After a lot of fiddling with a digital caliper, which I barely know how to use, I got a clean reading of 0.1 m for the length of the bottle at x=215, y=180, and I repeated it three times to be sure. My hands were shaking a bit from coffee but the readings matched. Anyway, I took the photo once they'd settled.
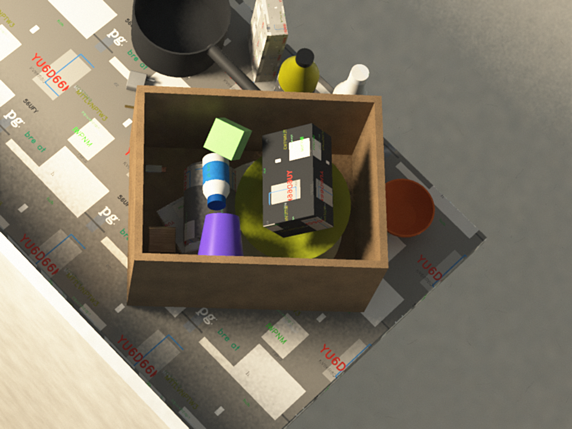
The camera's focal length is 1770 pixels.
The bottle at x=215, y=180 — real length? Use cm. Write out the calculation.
Actual size = 10.0 cm, as given
Answer: 10.0 cm
